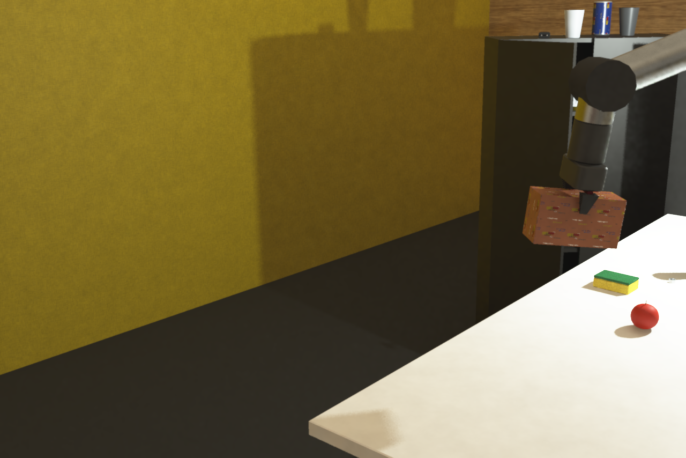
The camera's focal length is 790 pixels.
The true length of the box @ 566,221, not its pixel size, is 0.18 m.
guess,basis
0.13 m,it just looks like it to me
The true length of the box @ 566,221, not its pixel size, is 0.18 m.
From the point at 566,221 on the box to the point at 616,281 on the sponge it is 0.52 m.
